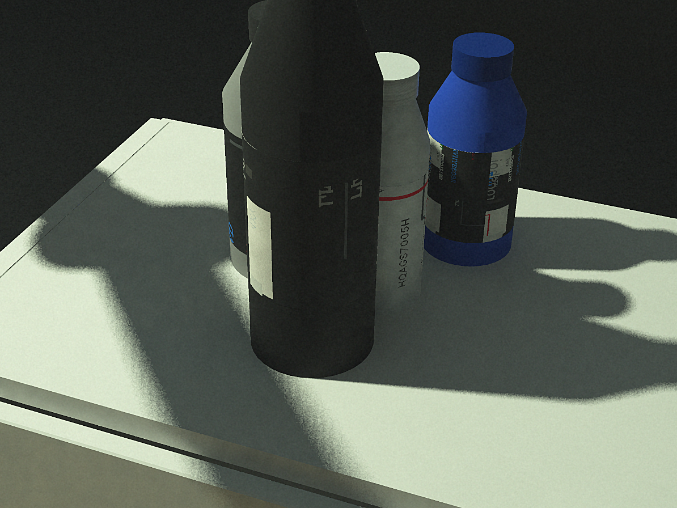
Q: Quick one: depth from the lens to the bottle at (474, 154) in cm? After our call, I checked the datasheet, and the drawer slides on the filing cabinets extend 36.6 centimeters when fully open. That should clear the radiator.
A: about 55.8 centimetres
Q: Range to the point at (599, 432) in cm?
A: about 49.3 centimetres
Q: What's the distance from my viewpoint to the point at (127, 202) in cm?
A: about 64.6 centimetres
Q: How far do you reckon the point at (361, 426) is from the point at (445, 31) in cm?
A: about 325.7 centimetres
